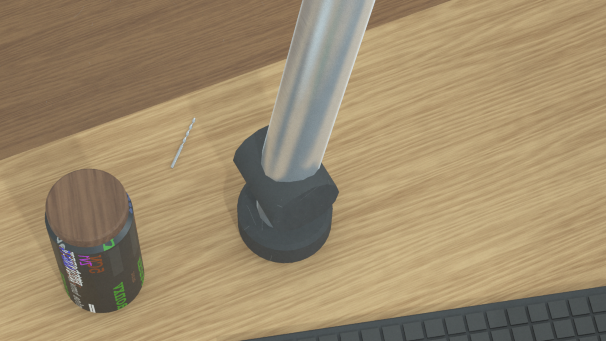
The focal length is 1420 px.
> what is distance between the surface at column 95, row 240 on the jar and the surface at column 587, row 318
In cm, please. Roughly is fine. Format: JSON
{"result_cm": 45}
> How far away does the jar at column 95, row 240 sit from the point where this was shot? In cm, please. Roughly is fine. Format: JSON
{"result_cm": 115}
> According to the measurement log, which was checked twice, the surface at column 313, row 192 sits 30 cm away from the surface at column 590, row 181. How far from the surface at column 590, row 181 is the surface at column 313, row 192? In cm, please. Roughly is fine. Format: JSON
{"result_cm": 30}
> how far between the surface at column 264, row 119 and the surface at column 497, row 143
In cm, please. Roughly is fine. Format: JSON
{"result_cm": 23}
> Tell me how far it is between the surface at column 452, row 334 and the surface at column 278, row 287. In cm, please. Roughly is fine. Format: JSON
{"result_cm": 16}
